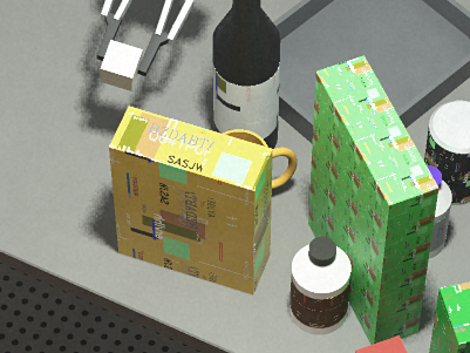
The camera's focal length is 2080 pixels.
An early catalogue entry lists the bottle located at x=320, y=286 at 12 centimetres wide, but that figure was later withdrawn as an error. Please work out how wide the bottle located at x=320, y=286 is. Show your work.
Depth ≈ 226.8 cm
Endpoints: (291, 283), (349, 288)
Span in the image = √((349 − 291)² + (288 − 283)²) = 58 px
Real span = depth × span in the image / focal length = 226.8 × 58 / 2080 = 6.3 cm
